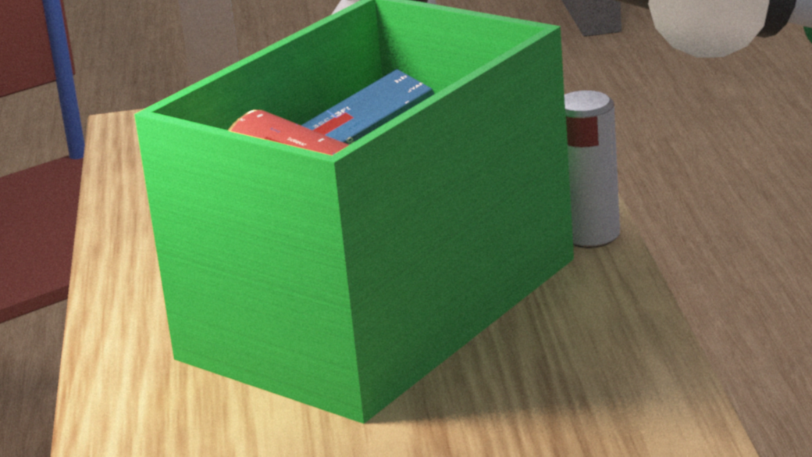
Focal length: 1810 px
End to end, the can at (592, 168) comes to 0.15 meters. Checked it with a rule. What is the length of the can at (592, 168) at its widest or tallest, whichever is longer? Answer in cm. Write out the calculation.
True size = 15.0 cm (given)
So the length is 15.0 cm.
